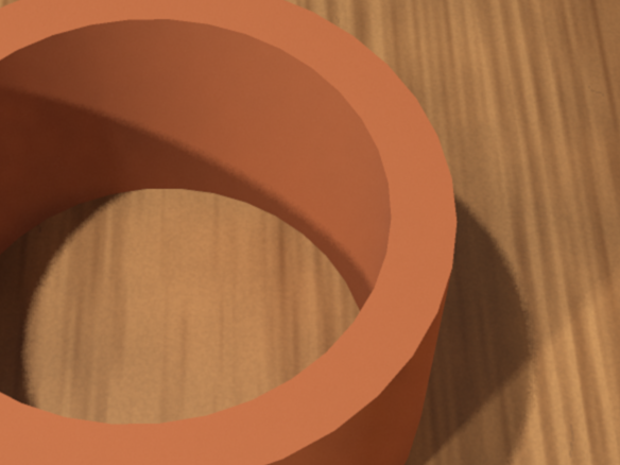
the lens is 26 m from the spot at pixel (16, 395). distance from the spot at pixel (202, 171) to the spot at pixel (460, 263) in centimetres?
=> 5.2cm
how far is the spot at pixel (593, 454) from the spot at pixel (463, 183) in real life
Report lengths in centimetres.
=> 6.1cm
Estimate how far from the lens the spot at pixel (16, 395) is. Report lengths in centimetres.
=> That 26 m doesn't fit this picture. I'd estimate 26cm.
